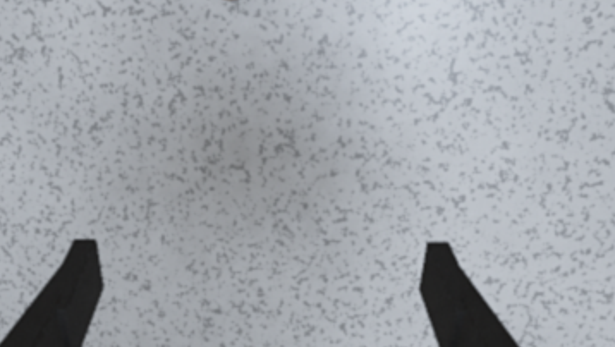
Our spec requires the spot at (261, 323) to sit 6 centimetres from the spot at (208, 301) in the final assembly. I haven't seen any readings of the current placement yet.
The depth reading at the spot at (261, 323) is 44 centimetres.
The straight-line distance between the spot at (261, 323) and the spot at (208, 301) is 4 centimetres.
